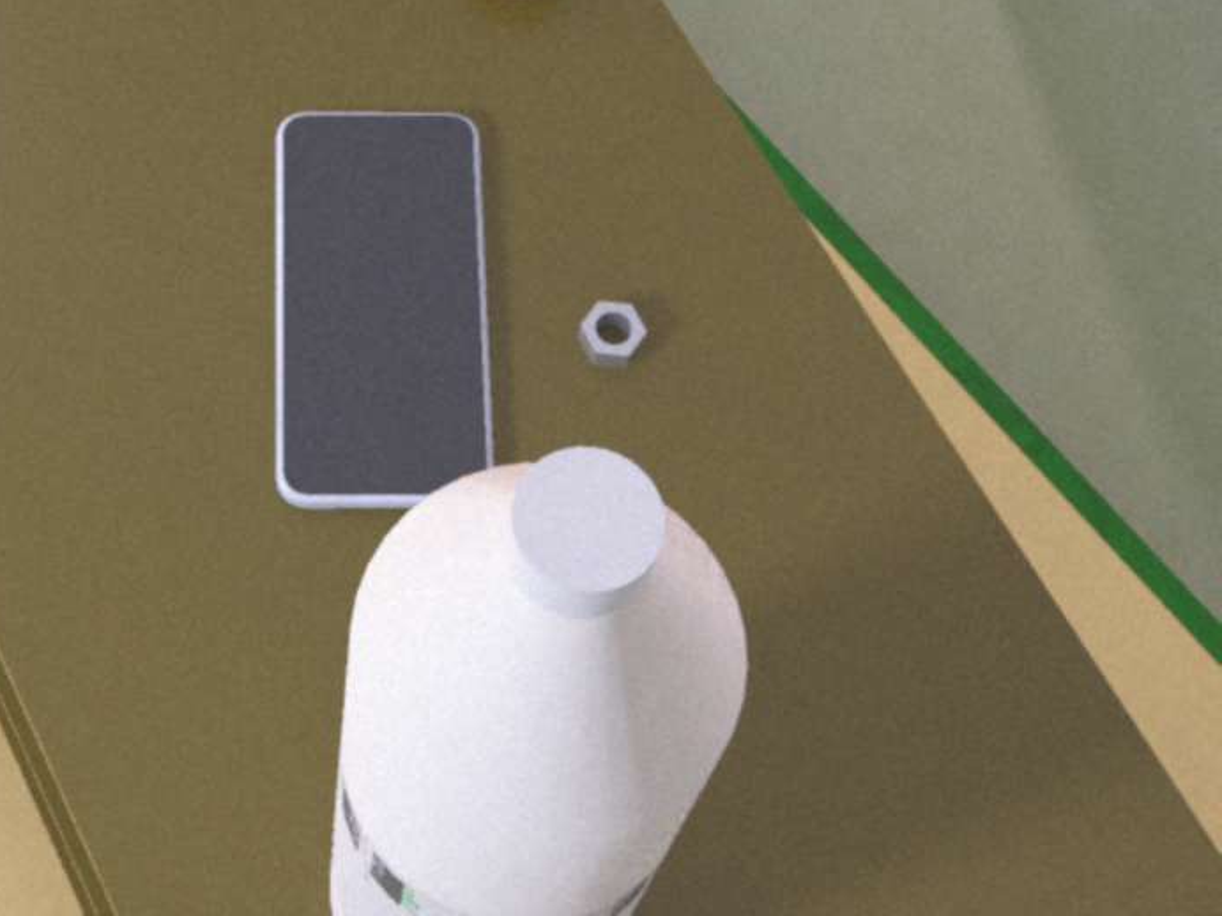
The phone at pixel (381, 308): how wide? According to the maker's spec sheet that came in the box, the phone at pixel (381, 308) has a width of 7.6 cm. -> 7.6 cm.
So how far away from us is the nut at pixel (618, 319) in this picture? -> 91.5 cm.
